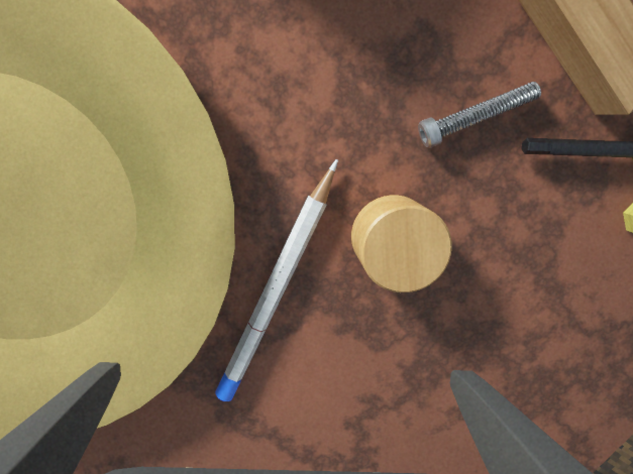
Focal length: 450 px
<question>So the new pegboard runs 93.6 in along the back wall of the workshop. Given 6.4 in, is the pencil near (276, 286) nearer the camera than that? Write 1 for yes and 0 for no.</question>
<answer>0</answer>
